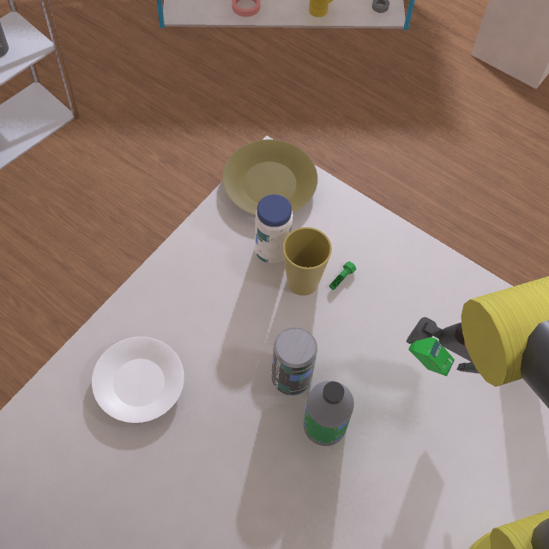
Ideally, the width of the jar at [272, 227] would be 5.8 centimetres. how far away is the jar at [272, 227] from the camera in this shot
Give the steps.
Actual size ≈ 5.9 cm
Endpoints: (255, 229), (291, 229)
Size in the image = 291 - 255 = 36 px
Focal length ≈ 830 px
Distance from the camera = focal length × actual size / size in the image = 830 × 5.9 / 36 = 136.0 cm
